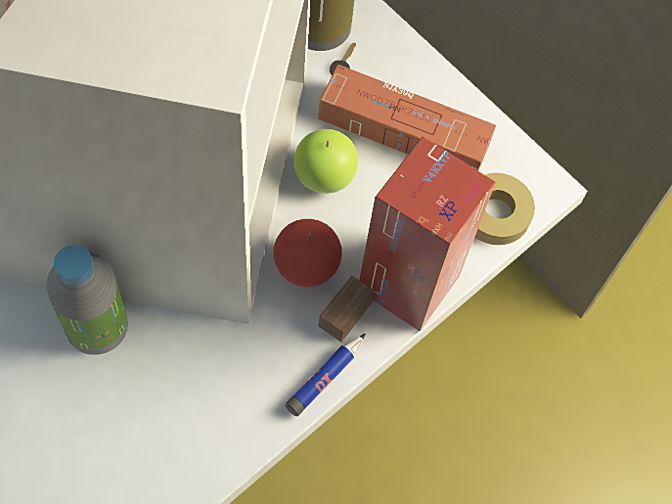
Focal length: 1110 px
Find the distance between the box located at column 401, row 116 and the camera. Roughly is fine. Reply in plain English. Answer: The range from the camera to the box located at column 401, row 116 is 110 centimetres.
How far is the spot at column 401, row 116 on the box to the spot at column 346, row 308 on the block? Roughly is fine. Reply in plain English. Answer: A string stretched from the spot at column 401, row 116 on the box to the spot at column 346, row 308 on the block would measure 21 centimetres.
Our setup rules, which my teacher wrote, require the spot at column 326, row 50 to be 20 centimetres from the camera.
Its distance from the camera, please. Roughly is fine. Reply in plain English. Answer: The camera sees the spot at column 326, row 50 at a depth of 118 centimetres.
